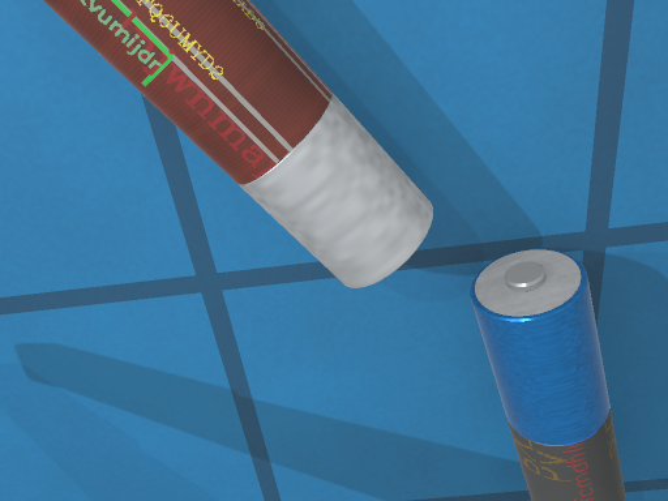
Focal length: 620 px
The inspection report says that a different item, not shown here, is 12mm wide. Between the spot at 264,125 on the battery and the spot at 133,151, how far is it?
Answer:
24mm
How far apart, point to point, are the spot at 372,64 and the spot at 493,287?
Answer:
31mm
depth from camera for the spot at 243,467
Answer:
107mm
